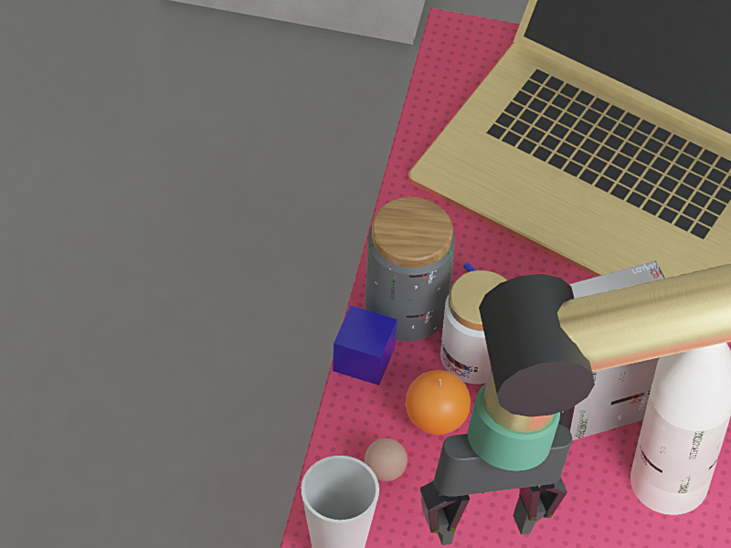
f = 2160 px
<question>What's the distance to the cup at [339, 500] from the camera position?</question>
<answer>About 202 centimetres</answer>
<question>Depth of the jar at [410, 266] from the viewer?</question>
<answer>About 208 centimetres</answer>
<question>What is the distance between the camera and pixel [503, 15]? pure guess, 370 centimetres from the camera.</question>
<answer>About 336 centimetres</answer>
